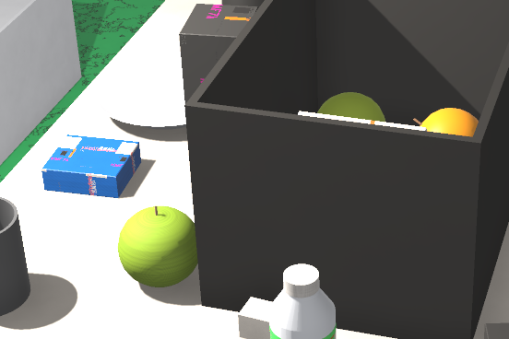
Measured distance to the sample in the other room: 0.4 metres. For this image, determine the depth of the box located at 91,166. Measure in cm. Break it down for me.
Physical size ≈ 9.6 cm
Opposite edges: (47, 161), (135, 170)
Size in pixels = √((135 − 47)² + (170 − 161)²) = 88 px
Focal length ≈ 1330 px
Depth = focal length × physical size ÷ size in pixels = 1330 × 9.6 ÷ 88 = 145.1 cm
